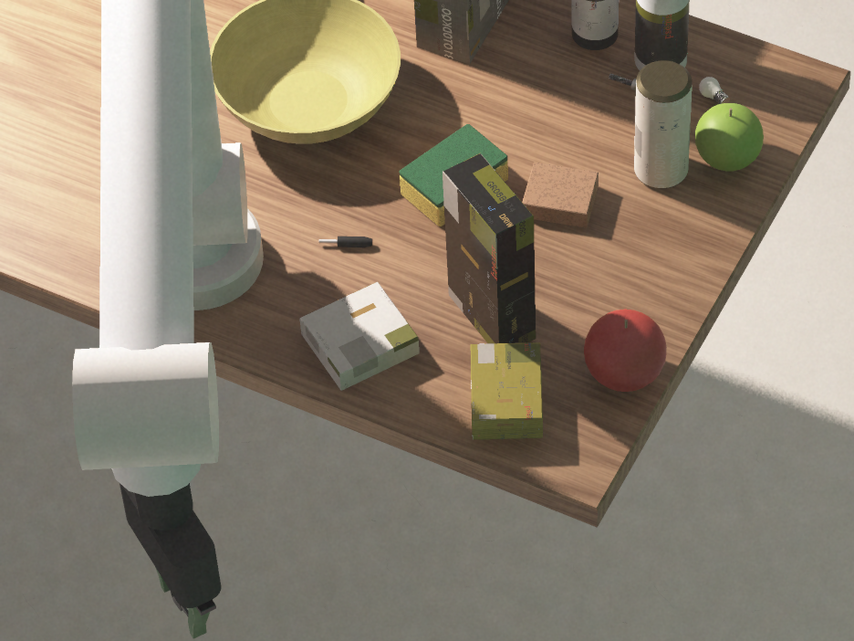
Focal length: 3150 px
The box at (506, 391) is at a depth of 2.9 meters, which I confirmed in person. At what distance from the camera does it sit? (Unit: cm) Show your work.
Distance from the camera = 290.0 cm, as given
Answer: 290.0 cm
